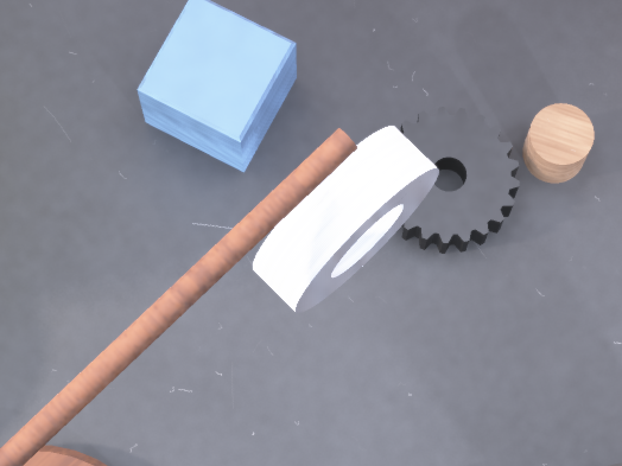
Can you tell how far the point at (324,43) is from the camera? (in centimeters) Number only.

85.4

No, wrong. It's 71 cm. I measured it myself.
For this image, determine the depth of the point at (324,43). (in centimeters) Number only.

71

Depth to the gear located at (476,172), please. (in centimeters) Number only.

68.3

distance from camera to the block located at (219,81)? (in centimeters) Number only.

66.5

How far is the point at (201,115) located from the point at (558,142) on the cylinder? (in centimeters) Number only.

12.1

